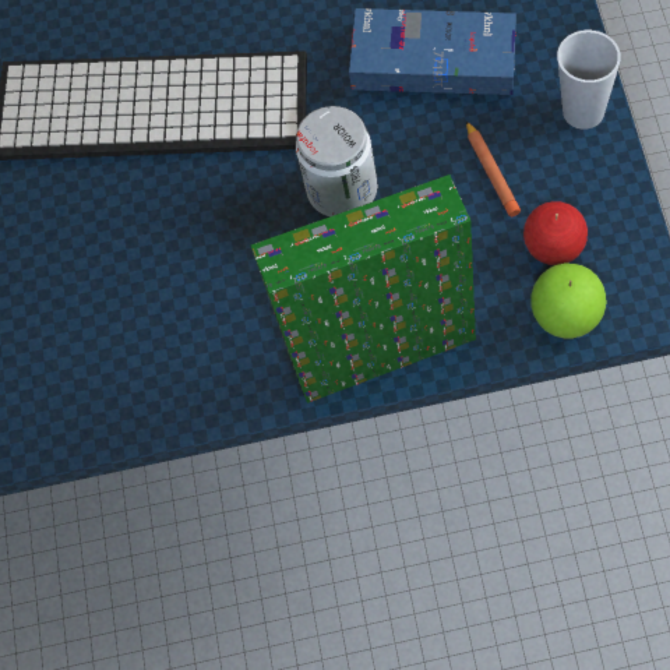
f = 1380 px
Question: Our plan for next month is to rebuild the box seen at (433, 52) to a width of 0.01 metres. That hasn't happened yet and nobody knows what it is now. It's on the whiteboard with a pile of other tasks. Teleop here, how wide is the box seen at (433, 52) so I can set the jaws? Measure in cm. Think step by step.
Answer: Depth ≈ 162.4 cm
Opposite edges: (431, 91), (433, 11)
Size in the image = √((433 - 431)² + (91 - 11)²) = 80 px
True size = depth × size in the image / focal length = 162.4 × 80 / 1380 = 9.4 cm
